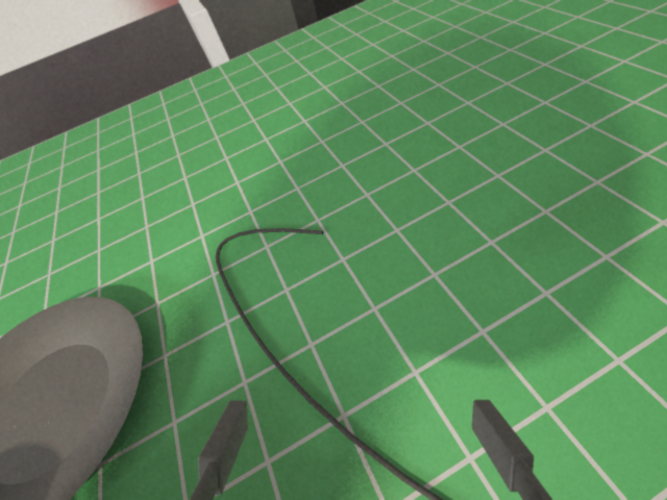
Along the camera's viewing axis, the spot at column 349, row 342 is 8.6 in out.
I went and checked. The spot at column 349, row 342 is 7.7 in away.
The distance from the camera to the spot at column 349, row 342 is 7.7 in.
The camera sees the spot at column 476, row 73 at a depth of 12.8 in.
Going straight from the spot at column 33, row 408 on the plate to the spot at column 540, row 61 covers 19.4 in.
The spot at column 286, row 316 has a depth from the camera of 8.5 in.
